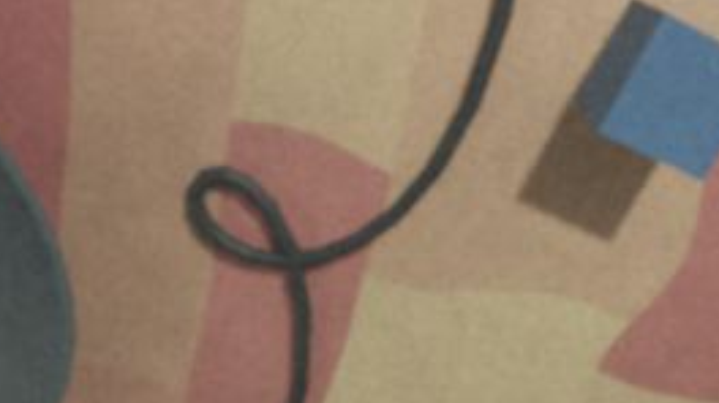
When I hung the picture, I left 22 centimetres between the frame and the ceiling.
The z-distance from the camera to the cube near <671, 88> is 19 centimetres.
